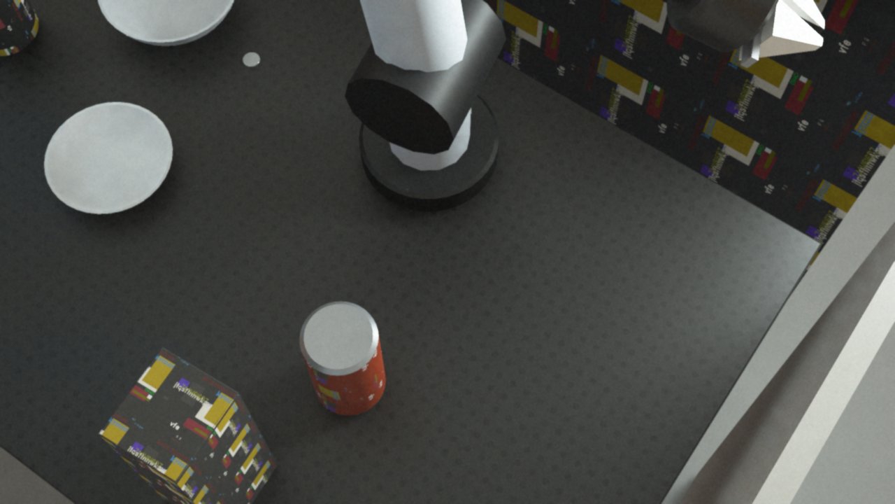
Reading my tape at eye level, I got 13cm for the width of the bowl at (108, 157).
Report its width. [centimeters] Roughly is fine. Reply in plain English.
13cm wide.

